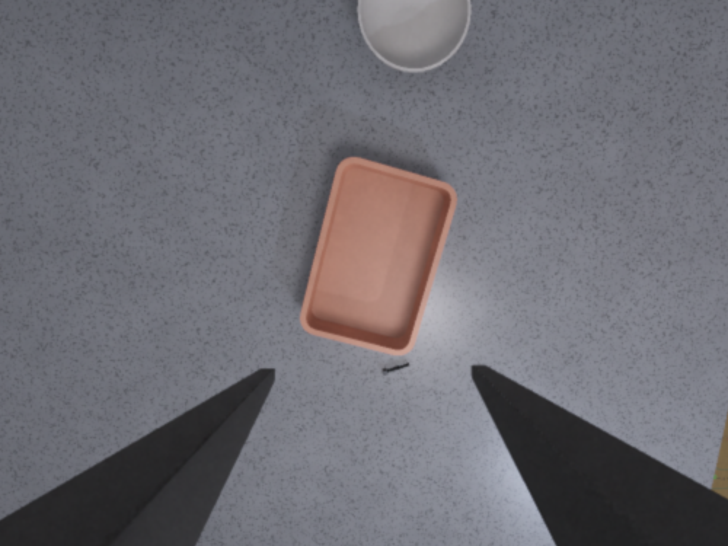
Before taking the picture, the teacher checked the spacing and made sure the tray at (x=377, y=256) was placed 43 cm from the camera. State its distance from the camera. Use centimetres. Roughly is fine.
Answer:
Based on your figure, 43 cm.
